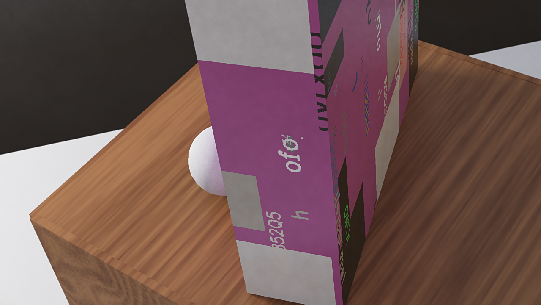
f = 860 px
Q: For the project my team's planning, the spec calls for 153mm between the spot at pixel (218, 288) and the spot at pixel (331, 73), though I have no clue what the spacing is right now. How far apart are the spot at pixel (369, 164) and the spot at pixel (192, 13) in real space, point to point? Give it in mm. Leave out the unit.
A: 162
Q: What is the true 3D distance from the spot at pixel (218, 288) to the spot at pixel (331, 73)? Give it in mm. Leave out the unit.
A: 171
